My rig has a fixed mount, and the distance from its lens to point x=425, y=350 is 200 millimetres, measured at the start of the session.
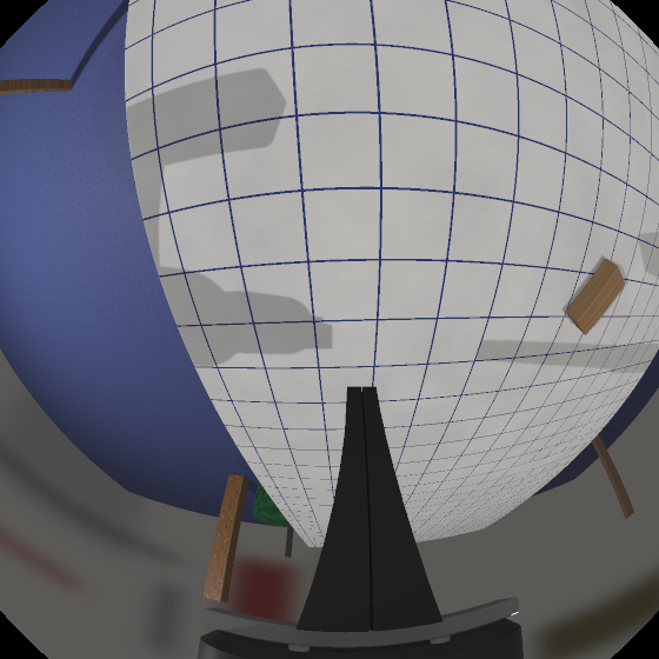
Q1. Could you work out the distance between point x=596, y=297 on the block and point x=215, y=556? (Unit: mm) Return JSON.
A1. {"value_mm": 3352}

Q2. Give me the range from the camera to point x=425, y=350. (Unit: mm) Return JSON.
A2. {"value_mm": 200}

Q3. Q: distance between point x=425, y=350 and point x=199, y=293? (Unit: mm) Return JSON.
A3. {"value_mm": 174}

